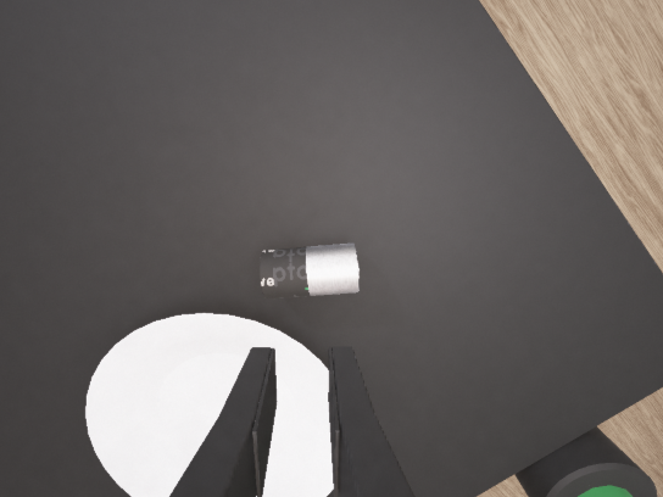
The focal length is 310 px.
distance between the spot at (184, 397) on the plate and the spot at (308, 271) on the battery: 160 mm
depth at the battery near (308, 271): 188 mm
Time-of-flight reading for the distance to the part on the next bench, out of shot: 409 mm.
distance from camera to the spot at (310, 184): 206 mm
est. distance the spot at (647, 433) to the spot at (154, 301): 2049 mm
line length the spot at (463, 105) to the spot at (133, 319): 278 mm
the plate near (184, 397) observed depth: 243 mm
